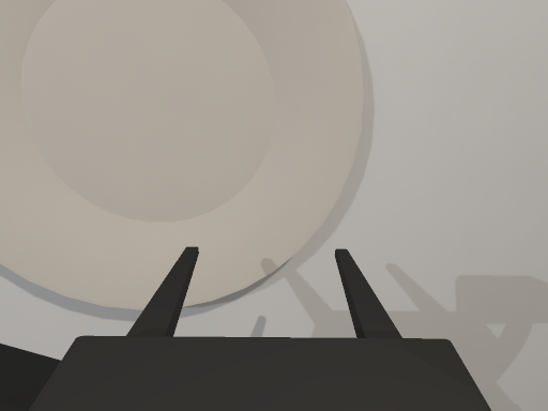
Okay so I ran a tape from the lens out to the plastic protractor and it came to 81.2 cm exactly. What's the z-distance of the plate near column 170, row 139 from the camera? 19.3 cm
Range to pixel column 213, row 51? 18.7 cm
